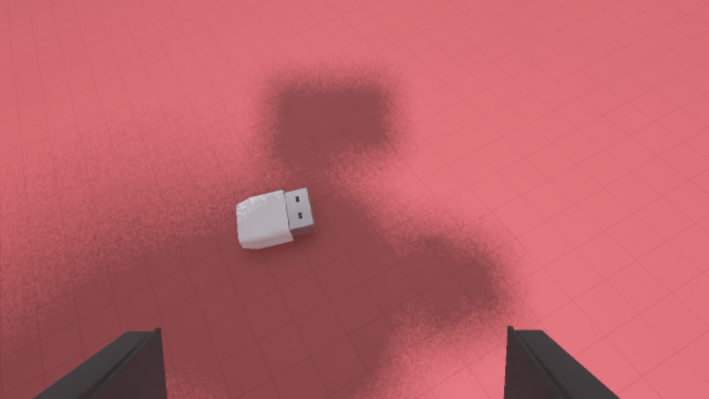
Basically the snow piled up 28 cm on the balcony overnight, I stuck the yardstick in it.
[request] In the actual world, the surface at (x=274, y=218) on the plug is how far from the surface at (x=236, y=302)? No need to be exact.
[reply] 3 cm
